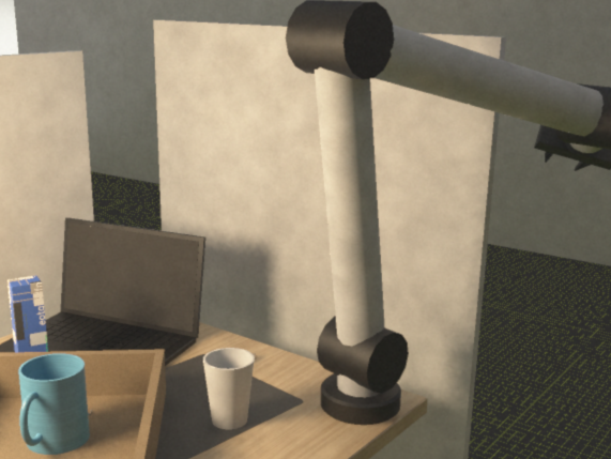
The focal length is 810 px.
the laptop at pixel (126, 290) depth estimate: 153.1 cm
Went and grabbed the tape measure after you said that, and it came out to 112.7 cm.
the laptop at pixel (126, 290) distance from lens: 112.7 cm
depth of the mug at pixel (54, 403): 80.5 cm
